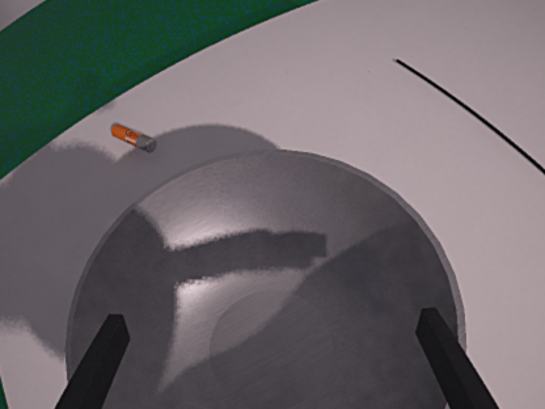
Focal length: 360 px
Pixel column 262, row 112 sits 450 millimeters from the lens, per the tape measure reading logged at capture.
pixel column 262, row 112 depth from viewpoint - 450 millimeters
